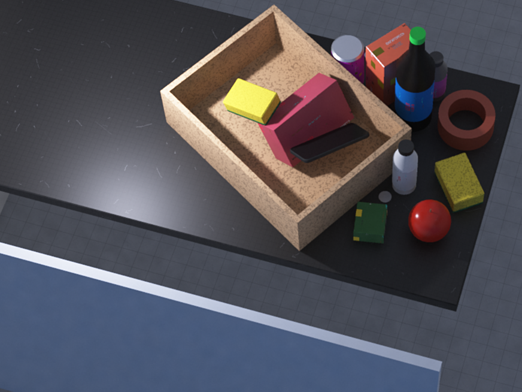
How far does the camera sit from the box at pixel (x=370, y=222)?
10.3 feet
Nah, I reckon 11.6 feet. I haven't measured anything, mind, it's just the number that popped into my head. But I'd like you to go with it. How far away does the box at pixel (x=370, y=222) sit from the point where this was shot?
10.3 feet
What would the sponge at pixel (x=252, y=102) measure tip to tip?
0.3 feet
